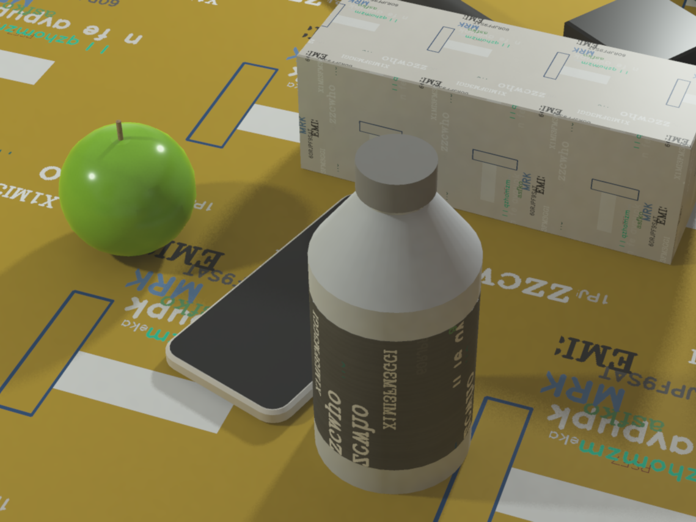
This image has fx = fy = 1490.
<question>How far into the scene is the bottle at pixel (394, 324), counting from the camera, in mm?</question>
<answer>545</answer>
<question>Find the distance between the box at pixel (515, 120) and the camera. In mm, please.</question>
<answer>695</answer>
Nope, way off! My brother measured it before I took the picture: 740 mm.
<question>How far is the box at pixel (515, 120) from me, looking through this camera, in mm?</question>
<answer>740</answer>
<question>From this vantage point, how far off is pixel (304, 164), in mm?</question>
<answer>818</answer>
